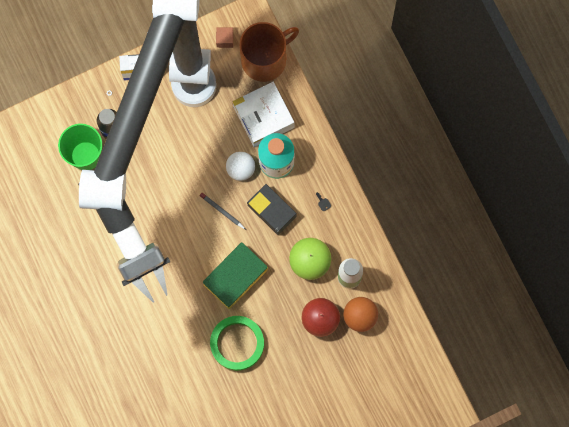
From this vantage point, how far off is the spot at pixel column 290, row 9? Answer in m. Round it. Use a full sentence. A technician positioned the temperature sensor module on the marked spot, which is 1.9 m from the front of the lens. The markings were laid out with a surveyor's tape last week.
The distance from the camera to the spot at pixel column 290, row 9 is 4.6 m.

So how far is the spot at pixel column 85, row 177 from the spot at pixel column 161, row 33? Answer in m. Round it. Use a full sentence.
The Euclidean distance from the spot at pixel column 85, row 177 to the spot at pixel column 161, row 33 measures 0.3 m.

